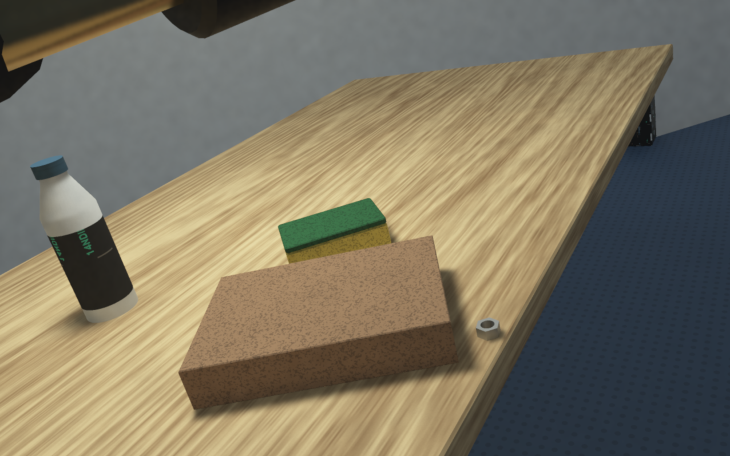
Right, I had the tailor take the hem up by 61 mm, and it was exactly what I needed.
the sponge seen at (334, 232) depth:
628 mm
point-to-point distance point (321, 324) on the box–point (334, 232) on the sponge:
170 mm
